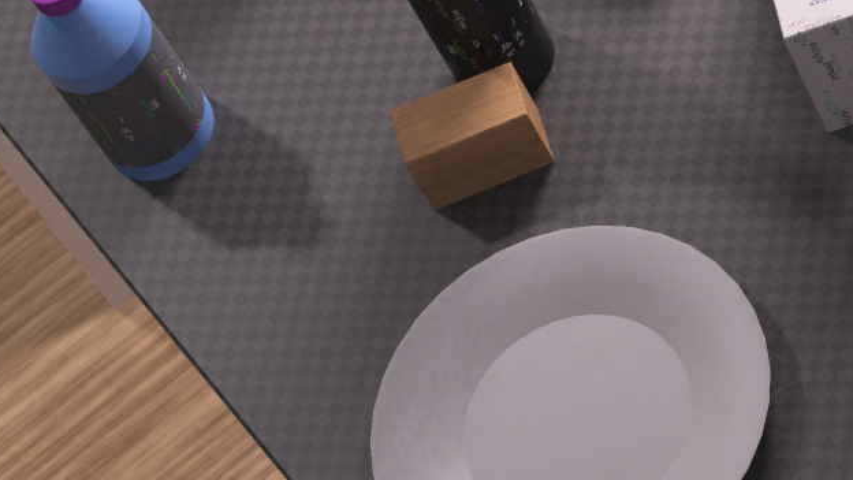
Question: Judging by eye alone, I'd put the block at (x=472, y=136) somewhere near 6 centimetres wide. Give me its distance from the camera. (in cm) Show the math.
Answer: Real size ≈ 8.0 cm
Edge pixels: (404, 163), (537, 109)
Apparent size = √((537 − 404)² + (163 − 109)²) = 144 px
Focal length ≈ 4020 px
Distance = focal length × real size ÷ apparent size = 4020 × 8.0 ÷ 144 = 223.3 cm
